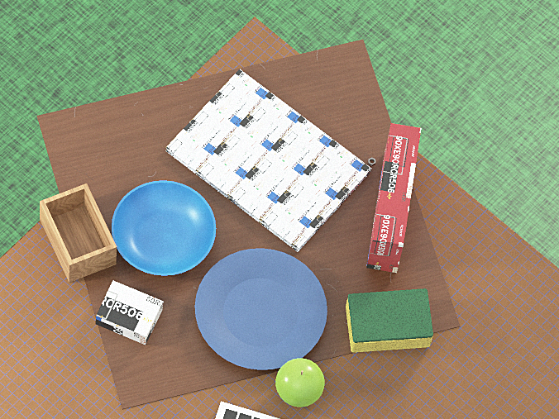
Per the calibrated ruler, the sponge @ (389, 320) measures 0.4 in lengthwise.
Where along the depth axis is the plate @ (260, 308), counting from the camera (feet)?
14.6 feet
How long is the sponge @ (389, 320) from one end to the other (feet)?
Roughly 0.4 feet. The 0.4 in figure must have the wrong number or unit.
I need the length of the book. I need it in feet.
0.8 feet
